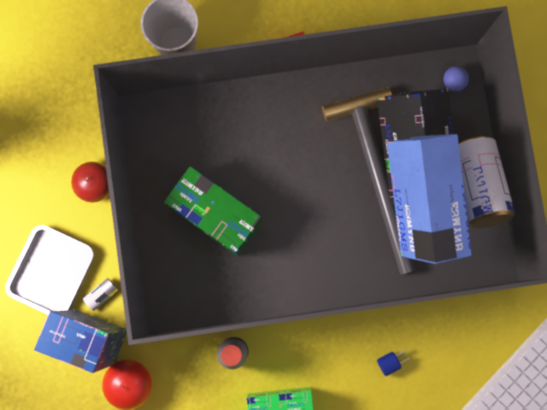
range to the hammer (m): 1.4
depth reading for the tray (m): 1.4
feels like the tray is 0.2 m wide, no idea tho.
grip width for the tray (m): 0.1
